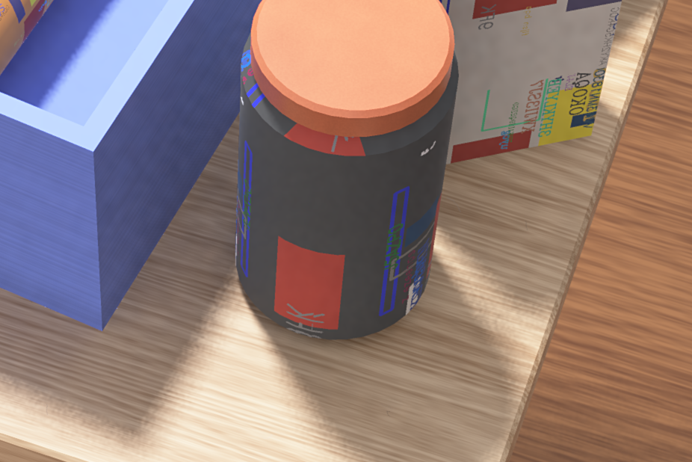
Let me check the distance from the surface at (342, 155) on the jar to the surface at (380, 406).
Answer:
13 cm or so.
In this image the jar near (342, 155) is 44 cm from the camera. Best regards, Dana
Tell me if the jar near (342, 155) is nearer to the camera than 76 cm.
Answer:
Yes.
